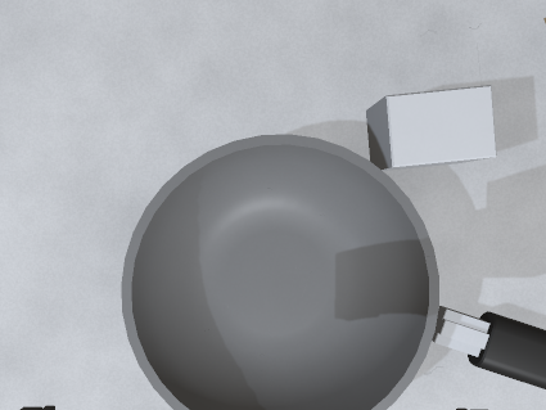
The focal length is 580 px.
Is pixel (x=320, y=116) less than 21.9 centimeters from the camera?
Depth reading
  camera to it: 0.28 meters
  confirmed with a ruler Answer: no
